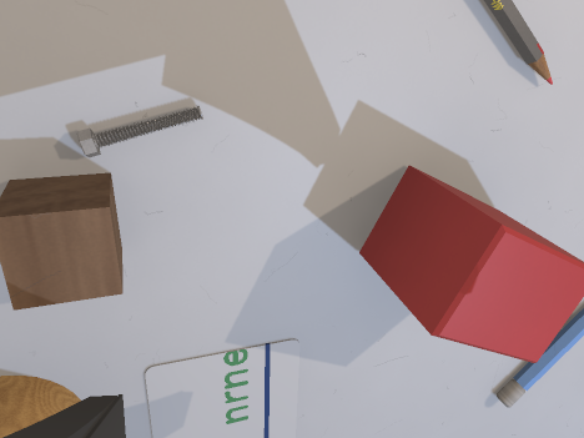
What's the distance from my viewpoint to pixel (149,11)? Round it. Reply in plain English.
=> Relative to the camera, pixel (149,11) sits at a depth of 5 inches.
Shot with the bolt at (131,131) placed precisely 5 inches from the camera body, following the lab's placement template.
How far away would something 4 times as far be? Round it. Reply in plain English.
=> That would be 20 inches.
